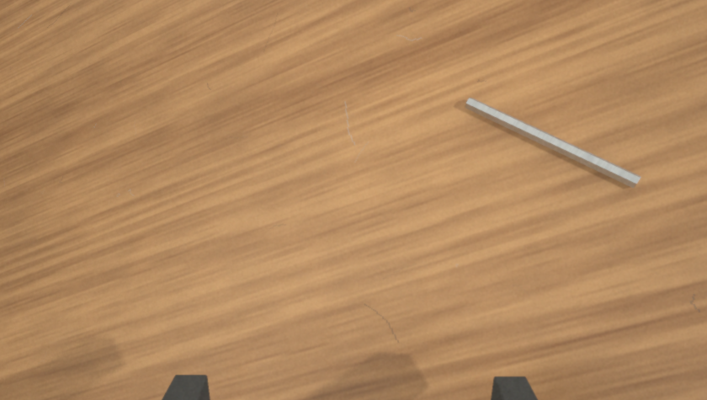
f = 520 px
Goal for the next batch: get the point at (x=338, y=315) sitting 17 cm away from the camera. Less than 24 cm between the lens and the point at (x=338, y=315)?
Yes

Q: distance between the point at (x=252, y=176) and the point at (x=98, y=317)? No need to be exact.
9 cm

